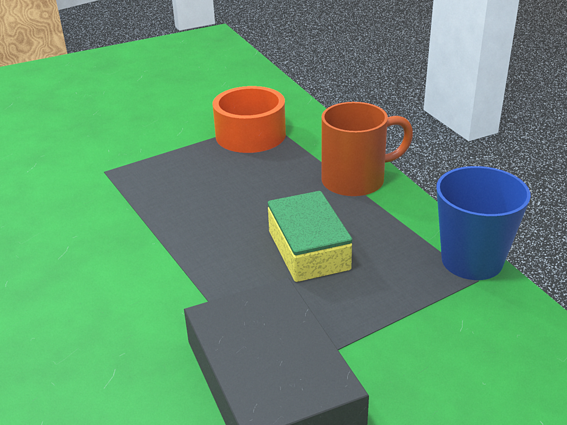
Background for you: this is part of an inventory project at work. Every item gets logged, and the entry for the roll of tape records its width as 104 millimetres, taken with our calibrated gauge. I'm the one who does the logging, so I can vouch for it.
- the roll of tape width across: 104 millimetres
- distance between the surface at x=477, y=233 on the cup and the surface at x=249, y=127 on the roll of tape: 400 millimetres
